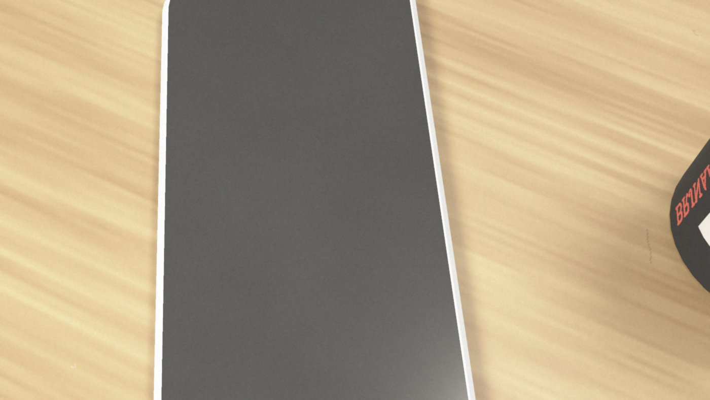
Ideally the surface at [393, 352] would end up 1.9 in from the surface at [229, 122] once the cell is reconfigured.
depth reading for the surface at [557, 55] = 10.6 in
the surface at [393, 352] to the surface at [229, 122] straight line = 3.1 in
